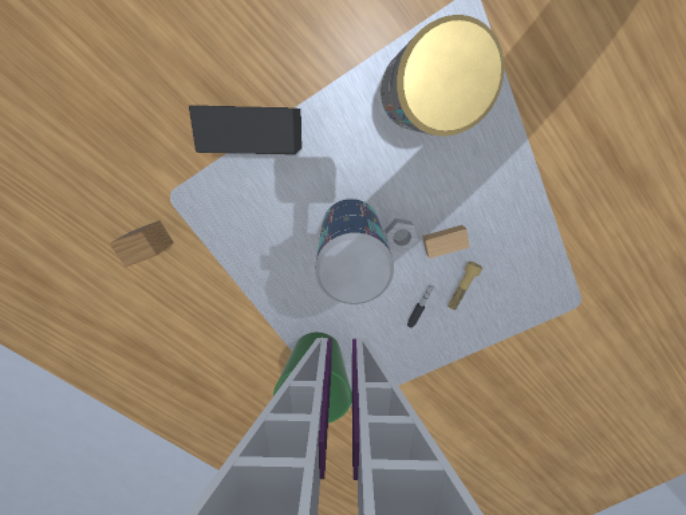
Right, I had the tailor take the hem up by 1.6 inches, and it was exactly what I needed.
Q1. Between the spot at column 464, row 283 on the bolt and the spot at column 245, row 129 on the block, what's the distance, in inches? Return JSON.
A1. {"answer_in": 11.6}

